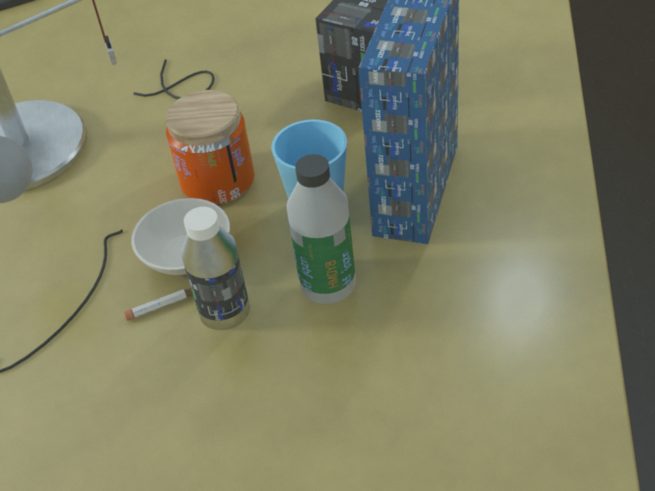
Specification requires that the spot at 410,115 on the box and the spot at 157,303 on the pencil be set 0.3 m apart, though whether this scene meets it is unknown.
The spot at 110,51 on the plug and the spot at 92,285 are 0.28 m apart.
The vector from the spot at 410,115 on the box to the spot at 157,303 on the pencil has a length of 0.31 m.
